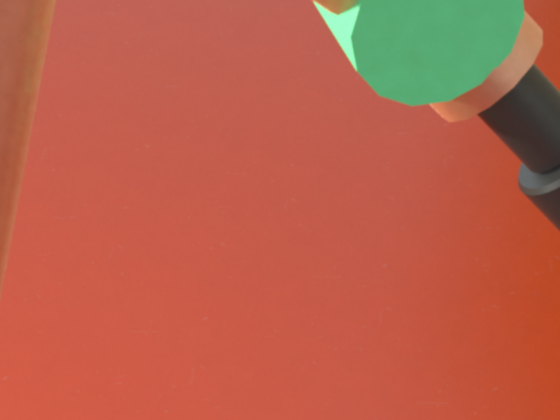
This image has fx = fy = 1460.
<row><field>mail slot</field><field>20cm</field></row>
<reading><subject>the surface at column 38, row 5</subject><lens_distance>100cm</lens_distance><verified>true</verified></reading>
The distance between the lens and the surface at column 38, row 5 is 100cm.
